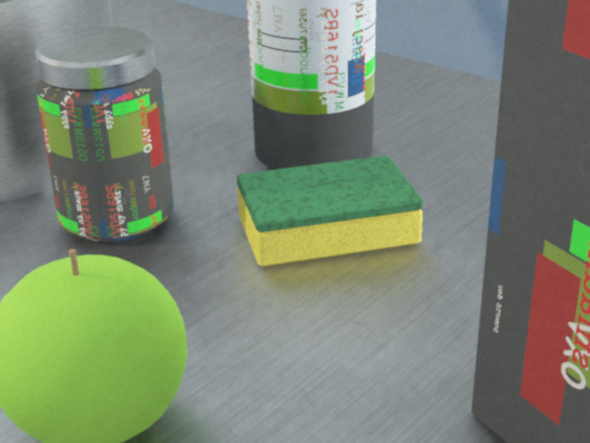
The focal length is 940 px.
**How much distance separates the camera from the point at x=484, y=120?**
About 63.9 centimetres.

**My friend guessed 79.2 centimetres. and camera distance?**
About 63.9 centimetres.

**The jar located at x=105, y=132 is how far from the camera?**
About 47.2 centimetres.

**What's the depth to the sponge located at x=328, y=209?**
About 47.9 centimetres.

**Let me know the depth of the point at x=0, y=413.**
About 38.9 centimetres.

